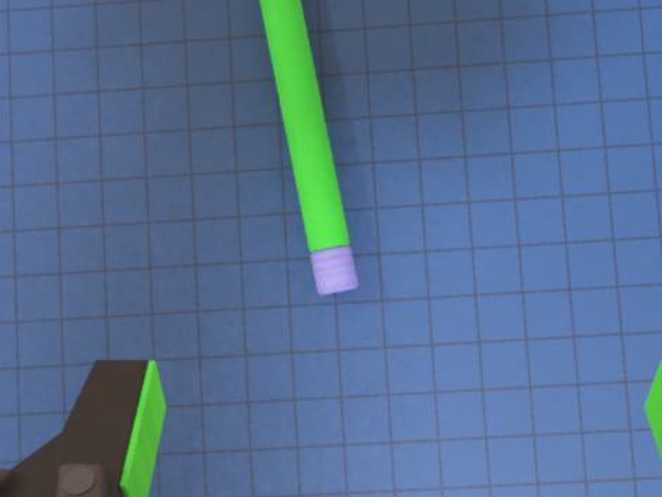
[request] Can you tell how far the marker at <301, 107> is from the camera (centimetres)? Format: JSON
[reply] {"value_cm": 26.4}
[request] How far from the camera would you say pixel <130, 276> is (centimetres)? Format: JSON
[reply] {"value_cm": 27.7}
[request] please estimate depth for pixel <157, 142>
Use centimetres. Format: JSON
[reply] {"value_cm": 27.9}
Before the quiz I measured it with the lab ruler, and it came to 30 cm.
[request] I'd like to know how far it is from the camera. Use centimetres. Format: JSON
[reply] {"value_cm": 30}
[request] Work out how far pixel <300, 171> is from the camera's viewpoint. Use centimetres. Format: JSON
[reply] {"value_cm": 28.5}
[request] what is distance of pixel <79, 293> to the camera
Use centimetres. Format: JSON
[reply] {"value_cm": 29.8}
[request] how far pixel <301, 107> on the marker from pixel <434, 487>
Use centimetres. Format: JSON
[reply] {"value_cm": 14.1}
